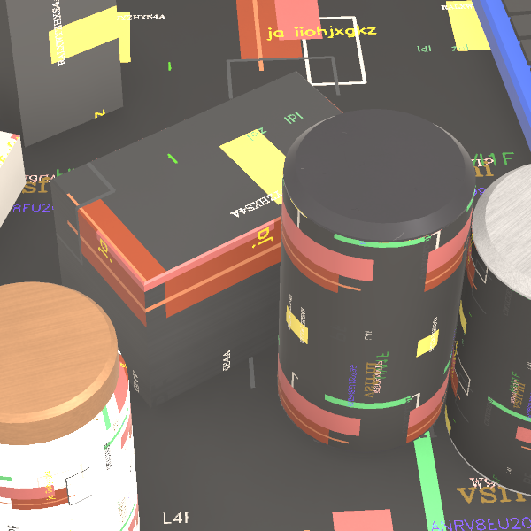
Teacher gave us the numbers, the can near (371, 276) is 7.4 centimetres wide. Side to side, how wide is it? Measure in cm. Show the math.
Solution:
Actual size = 7.4 cm (from the question)
There's nothing to calculate: the width is 7.4 cm.
